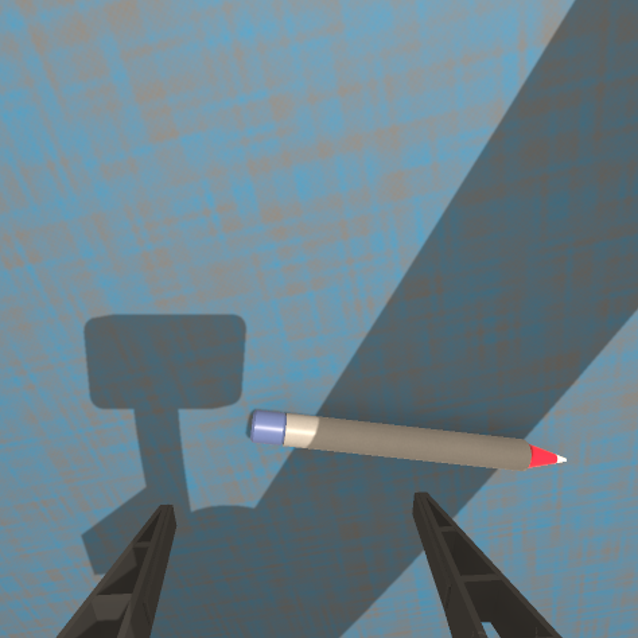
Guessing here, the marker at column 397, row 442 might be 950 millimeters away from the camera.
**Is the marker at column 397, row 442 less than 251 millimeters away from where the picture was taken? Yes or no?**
Yes

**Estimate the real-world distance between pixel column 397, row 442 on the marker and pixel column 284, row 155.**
I'd say 102 millimeters.

